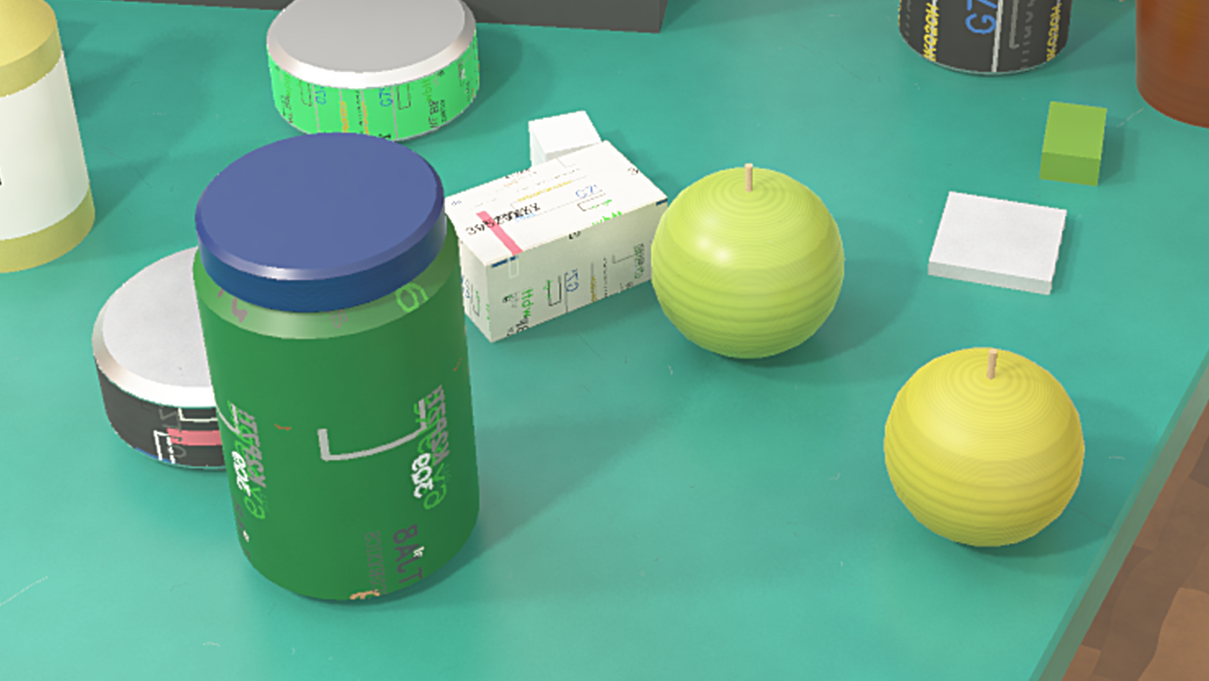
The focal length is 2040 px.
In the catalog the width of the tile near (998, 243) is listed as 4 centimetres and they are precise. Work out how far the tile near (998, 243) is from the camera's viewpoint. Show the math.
True size ≈ 4.0 cm (given)
Edges: (937, 232), (1056, 252)
Apparent size = √((1056 - 937)² + (252 - 232)²) = 121 px
Distance from the camera = focal length × true size / apparent size = 2040 × 4.0 / 121 = 67.4 cm
